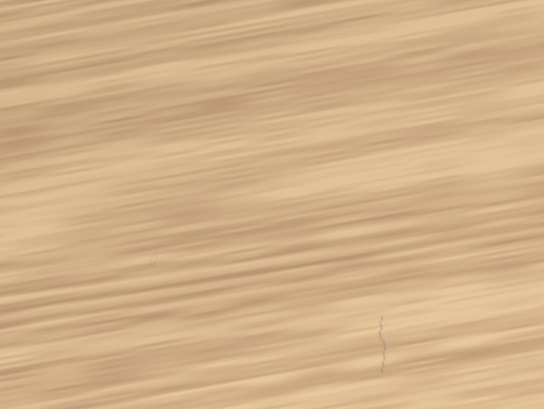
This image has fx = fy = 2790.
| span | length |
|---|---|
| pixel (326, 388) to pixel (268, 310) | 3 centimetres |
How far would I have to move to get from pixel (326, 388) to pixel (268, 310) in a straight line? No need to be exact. 3 centimetres.
